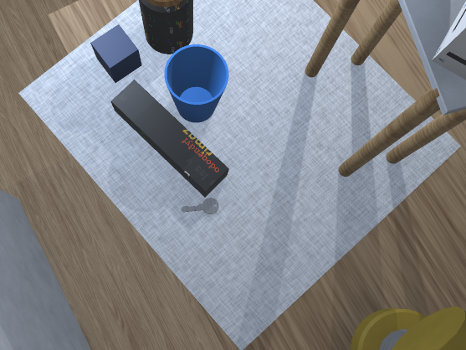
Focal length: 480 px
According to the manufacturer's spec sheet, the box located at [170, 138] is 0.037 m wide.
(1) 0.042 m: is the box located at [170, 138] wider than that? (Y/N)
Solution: N
